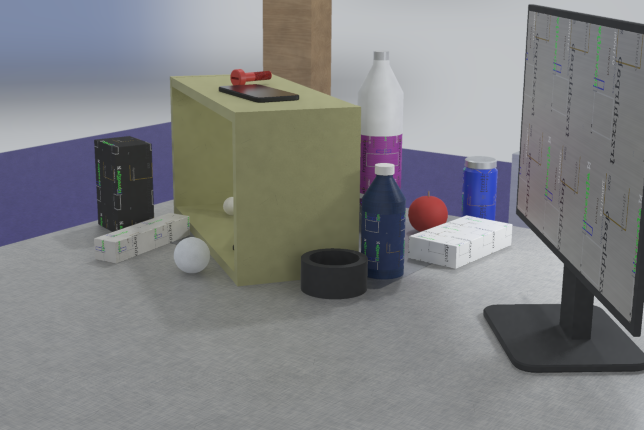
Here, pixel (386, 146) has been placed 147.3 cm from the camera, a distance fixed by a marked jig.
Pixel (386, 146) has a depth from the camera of 147.3 cm.
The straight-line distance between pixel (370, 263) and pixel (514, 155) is 253.9 cm.
